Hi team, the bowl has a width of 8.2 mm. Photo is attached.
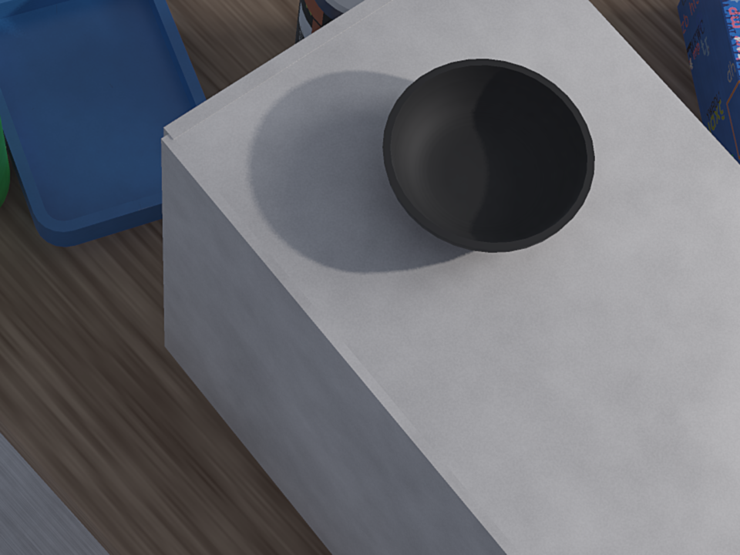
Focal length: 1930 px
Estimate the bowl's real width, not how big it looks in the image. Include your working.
8.2 mm can't be right, so I'll go by the picture.
Distance from the camera ≈ 73.9 cm
Edges: (383, 155), (594, 155)
Apparent size = 594 - 383 = 211 px
Actual size = distance from the camera * apparent size / focal length = 73.9 * 211 / 1930 = 8.1 cm
